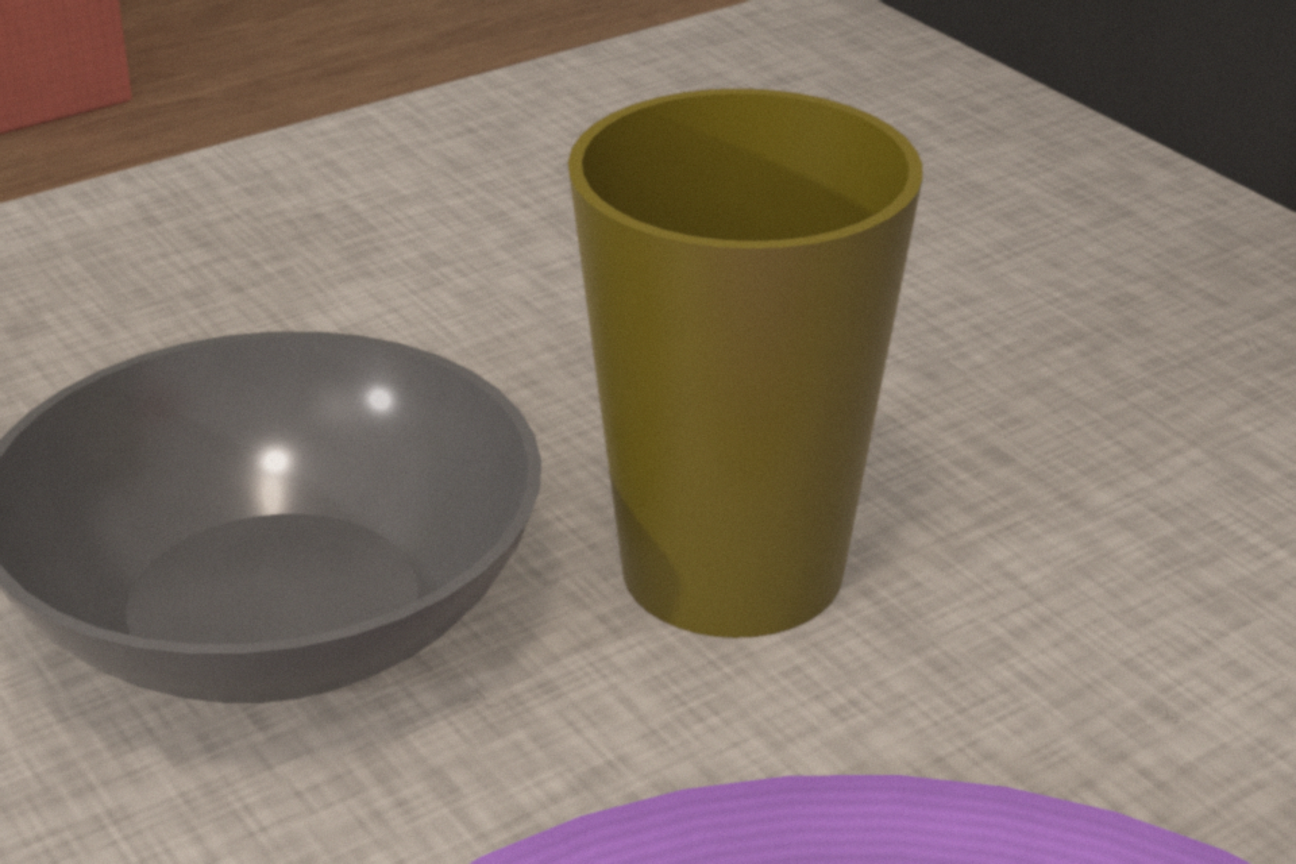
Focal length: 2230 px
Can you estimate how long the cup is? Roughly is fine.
12 cm.

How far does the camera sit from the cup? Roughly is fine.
46 cm.

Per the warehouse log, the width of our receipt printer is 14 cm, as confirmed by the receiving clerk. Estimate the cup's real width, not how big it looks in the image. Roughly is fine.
6 cm.

